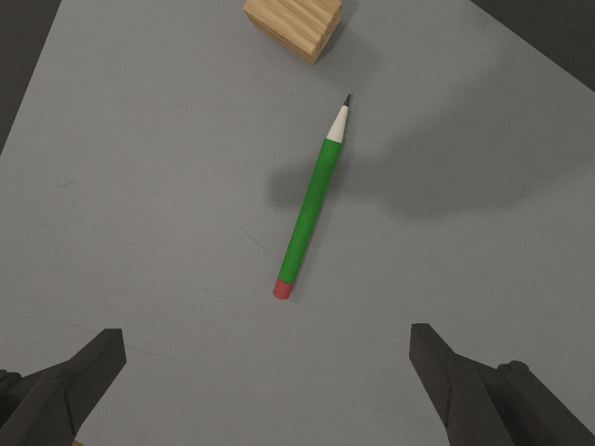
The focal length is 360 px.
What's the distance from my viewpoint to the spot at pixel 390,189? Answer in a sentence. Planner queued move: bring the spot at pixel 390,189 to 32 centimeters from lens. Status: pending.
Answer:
Along the camera's viewing axis, the spot at pixel 390,189 is 22.9 centimeters out.
